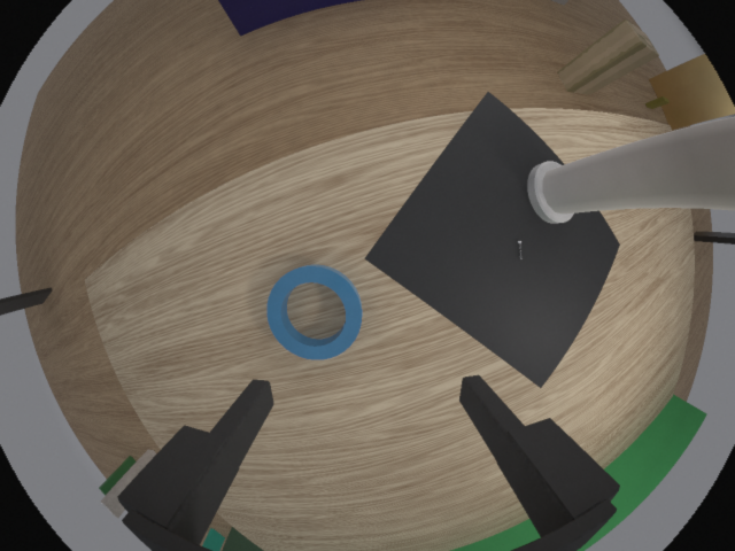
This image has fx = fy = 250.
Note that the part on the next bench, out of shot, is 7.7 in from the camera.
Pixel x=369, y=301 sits 11.9 in from the camera.
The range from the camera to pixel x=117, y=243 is 34 in.
